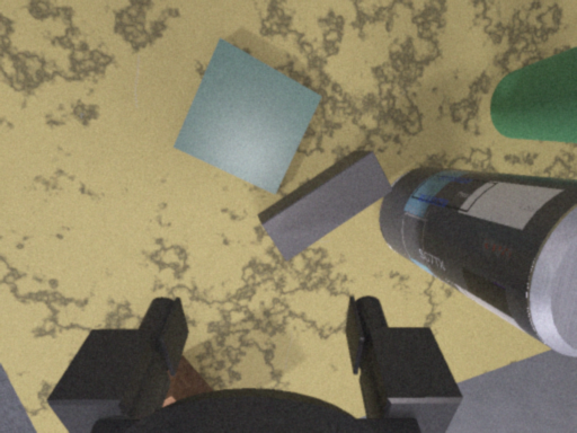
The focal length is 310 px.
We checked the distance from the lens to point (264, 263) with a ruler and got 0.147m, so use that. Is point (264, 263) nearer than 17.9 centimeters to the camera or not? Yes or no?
Yes.
